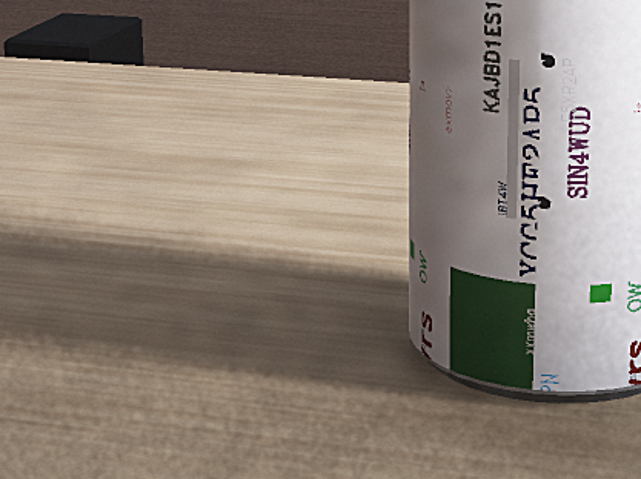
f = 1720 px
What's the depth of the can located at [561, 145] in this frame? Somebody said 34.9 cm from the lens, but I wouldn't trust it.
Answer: About 38.5 cm.
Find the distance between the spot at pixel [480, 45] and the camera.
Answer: About 38.5 cm.
